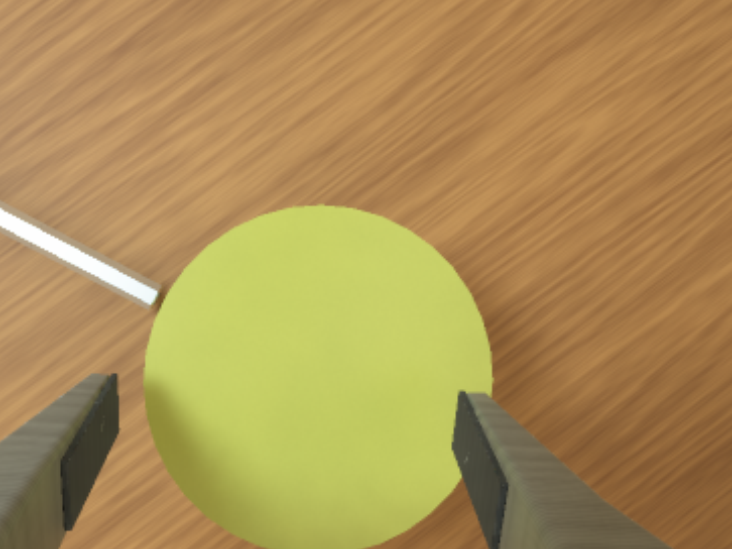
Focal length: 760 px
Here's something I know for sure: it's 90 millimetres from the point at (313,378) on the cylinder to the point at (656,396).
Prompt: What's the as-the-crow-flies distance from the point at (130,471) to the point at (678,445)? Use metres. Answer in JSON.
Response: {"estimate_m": 0.109}

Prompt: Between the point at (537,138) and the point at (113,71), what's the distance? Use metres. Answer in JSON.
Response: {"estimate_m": 0.083}

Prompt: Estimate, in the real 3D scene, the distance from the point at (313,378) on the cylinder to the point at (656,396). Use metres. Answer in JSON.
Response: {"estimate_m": 0.09}

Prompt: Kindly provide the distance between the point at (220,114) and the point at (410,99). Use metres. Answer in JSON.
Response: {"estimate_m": 0.037}

